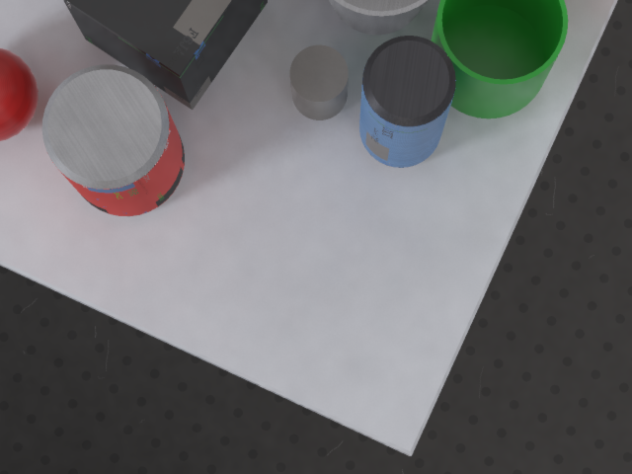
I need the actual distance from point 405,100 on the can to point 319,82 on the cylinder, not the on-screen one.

99 millimeters

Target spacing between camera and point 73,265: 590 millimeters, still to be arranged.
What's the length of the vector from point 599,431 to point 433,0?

795 millimeters

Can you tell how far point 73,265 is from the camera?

1064 millimeters

